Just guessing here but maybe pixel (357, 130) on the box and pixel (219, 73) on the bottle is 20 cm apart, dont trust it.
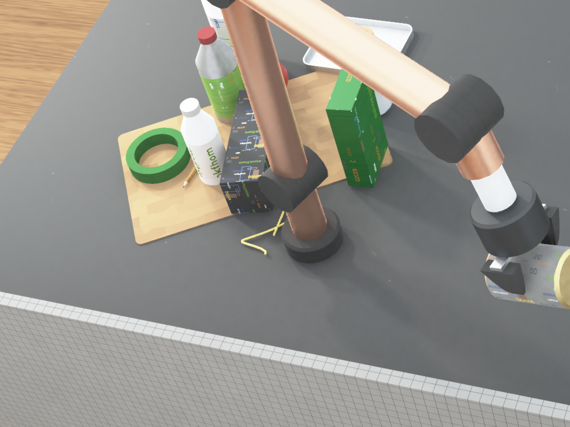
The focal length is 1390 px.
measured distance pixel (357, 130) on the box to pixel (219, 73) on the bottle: 30 cm.
